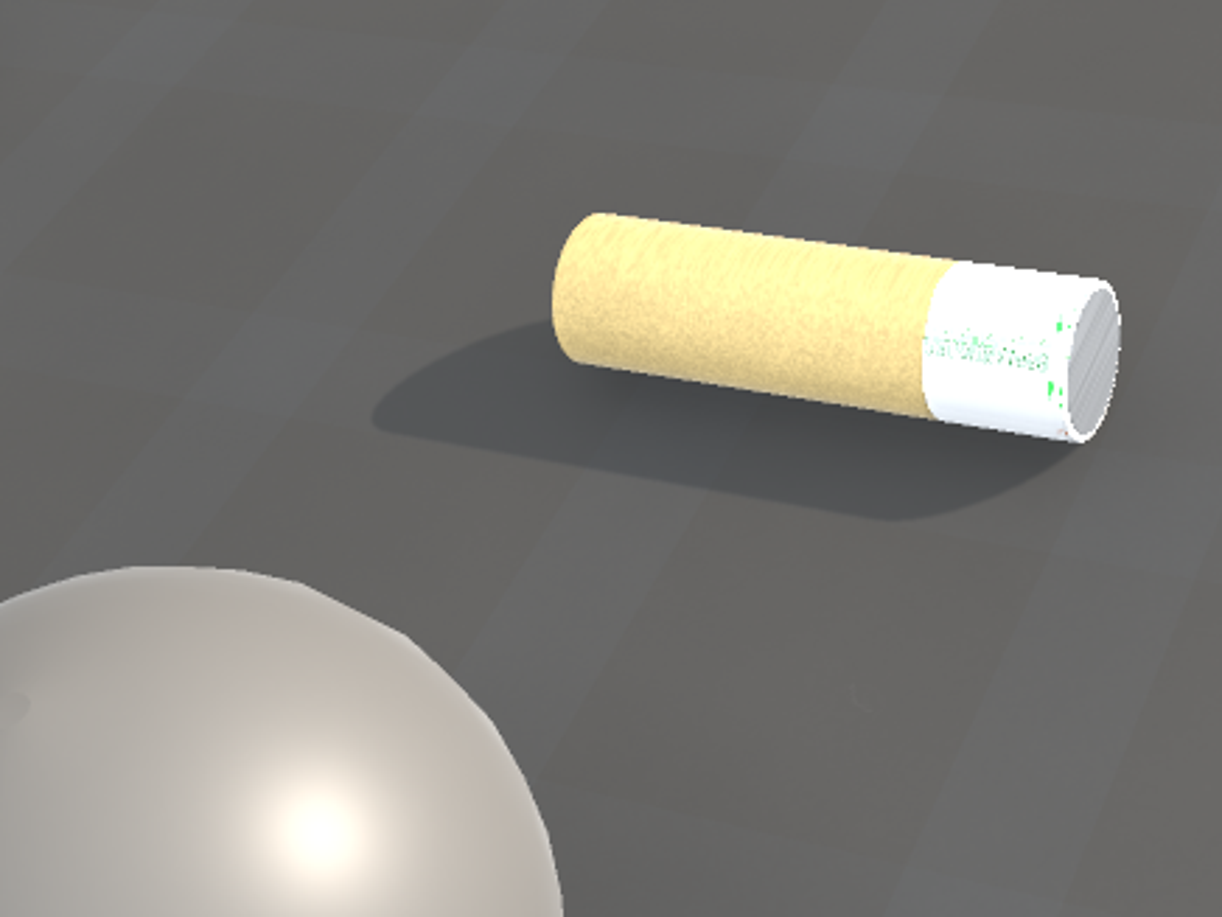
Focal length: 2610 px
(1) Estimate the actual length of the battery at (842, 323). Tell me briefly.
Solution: That's around 2.6 in.
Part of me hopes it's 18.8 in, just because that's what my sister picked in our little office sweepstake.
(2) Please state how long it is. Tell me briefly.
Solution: It's 2.6 in long.
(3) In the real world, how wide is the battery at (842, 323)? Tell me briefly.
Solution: 0.7 in
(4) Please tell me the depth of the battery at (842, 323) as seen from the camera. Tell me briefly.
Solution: The depth is 11.5 in.
